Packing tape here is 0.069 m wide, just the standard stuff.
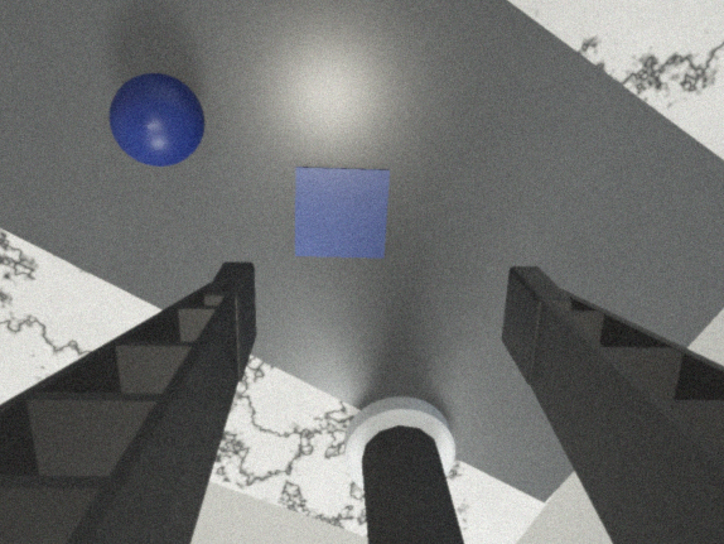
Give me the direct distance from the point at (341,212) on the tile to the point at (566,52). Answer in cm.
That's roughly 18.3 cm.

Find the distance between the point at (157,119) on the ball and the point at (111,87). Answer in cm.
I get 7.1 cm.

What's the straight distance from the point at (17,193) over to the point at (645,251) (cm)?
roughly 45.3 cm

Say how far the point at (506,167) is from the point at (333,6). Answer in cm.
Somewhere around 15.8 cm.

